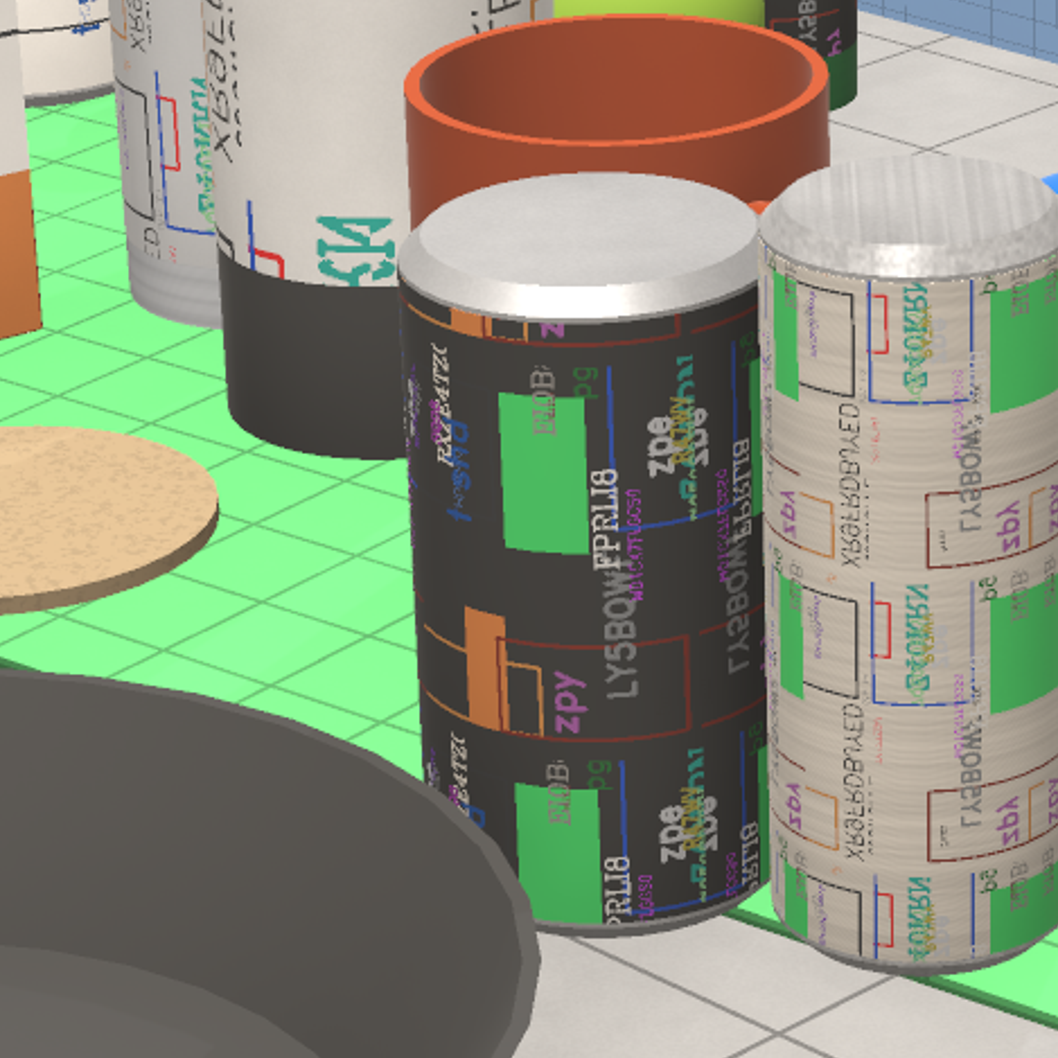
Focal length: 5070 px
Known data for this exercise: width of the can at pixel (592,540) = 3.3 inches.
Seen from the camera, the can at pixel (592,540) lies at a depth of 46.5 inches.
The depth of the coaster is 57.8 inches.
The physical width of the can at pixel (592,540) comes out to 3.3 inches.
